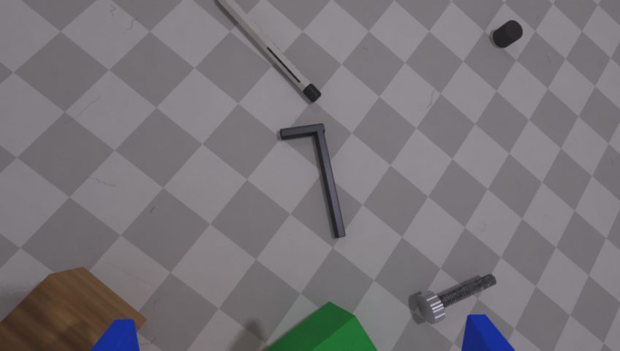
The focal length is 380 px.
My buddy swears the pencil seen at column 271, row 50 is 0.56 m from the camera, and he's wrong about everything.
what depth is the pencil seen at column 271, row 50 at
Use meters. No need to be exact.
0.25
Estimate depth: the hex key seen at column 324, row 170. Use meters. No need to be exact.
0.25
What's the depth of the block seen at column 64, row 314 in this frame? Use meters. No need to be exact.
0.17
